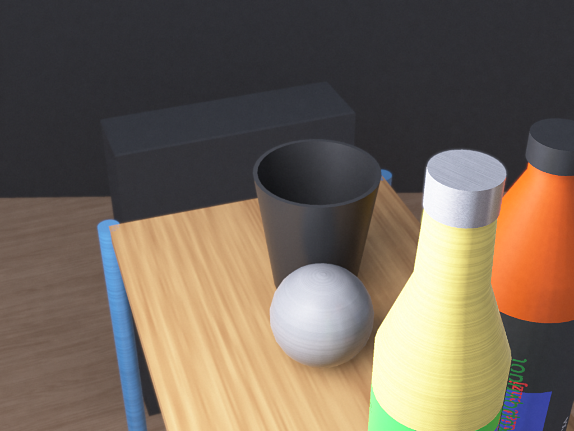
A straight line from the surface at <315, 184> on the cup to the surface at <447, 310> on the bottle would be 12 in long.
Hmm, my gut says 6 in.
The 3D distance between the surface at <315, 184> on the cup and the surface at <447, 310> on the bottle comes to 12 in.
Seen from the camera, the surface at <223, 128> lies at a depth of 83 in.
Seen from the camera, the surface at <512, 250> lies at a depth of 16 in.
